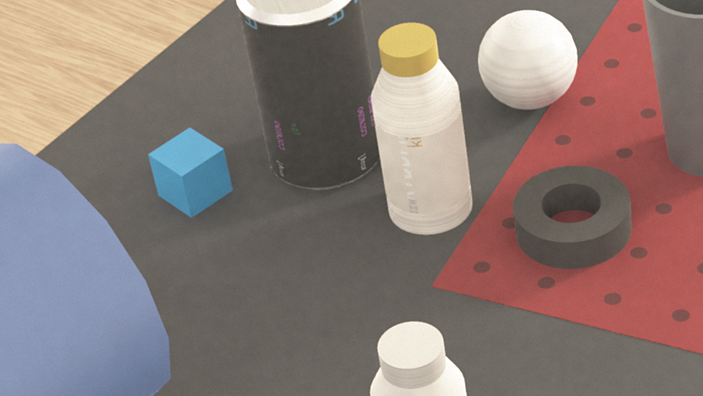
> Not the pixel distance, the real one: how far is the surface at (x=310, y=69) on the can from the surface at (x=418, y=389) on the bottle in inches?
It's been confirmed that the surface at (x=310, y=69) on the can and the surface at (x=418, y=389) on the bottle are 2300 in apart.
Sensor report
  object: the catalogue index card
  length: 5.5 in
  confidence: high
It looks closer to 9.5 in, so I'd double-check that 2300 in.
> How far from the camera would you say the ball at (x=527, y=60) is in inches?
46.1 in
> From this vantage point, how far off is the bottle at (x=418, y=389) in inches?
37.1 in
